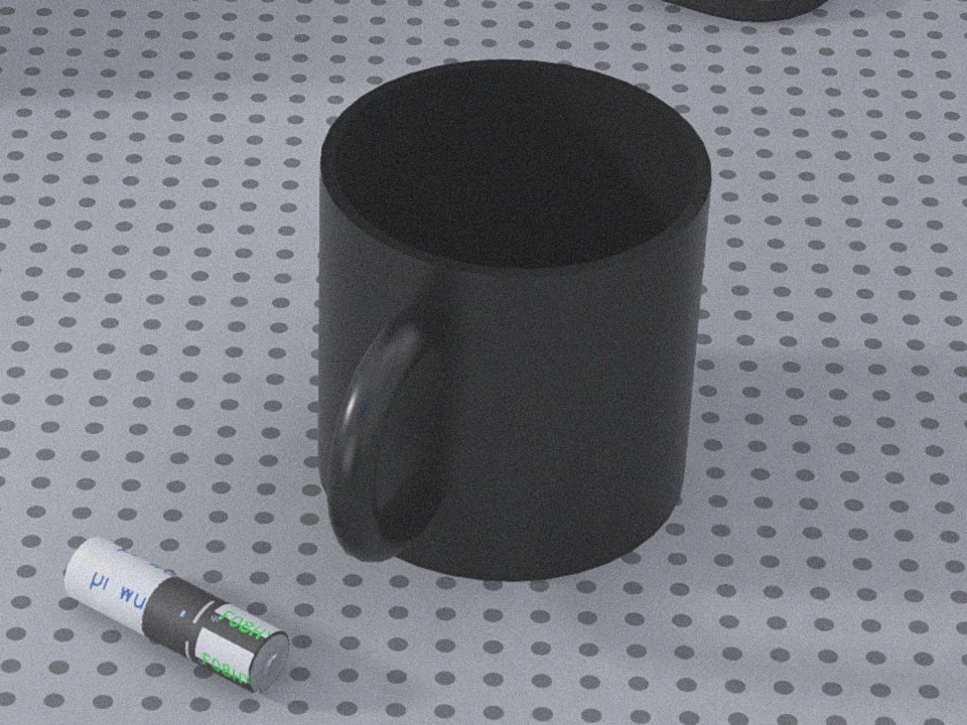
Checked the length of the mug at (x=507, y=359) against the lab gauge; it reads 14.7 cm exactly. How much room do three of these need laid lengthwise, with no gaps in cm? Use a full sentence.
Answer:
It works out to 44.1 cm.
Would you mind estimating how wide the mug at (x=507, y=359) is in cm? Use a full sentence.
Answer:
Edge to edge, the mug at (x=507, y=359) spans 10.3 cm.
